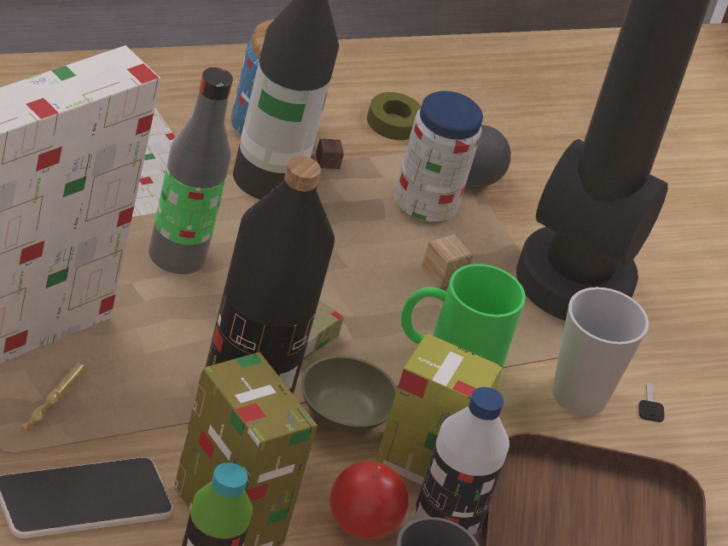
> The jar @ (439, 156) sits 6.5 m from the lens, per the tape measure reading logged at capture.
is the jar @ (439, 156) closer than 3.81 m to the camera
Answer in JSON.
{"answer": false}
